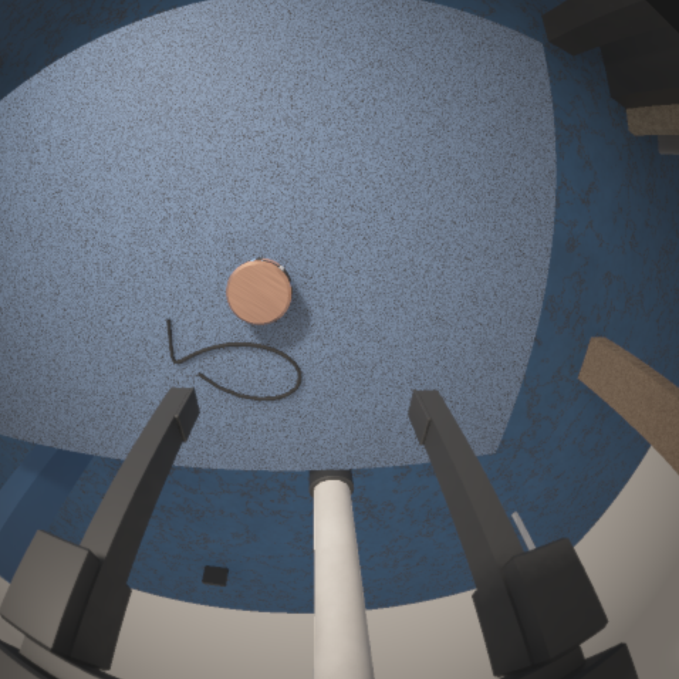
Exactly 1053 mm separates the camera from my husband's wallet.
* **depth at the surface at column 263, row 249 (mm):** 377
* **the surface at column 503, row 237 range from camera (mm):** 396
